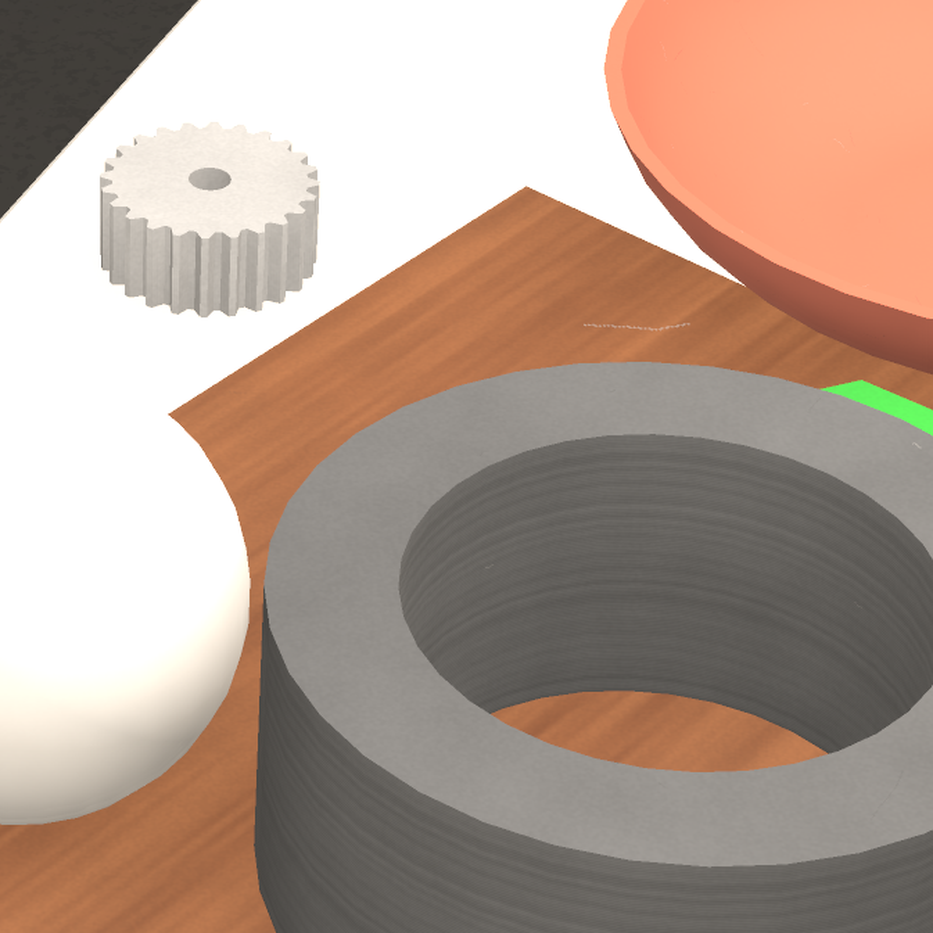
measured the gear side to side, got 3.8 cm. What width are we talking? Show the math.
Real span ≈ 3.8 cm (your figure)
No estimate is needed, so the answer is 3.8 cm.
